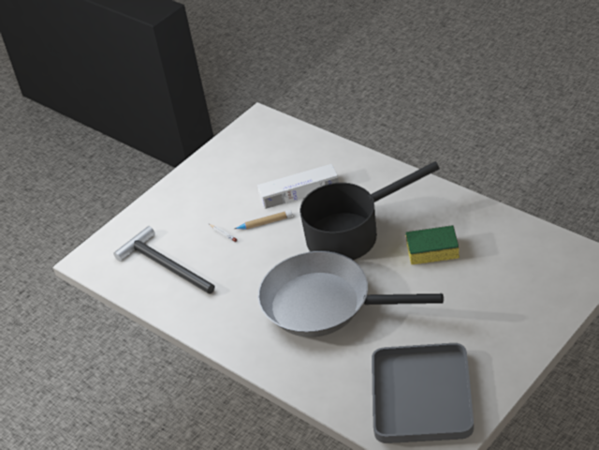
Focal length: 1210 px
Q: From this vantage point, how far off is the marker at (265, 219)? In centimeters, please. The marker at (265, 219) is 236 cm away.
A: 236
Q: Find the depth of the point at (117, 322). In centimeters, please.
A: 300
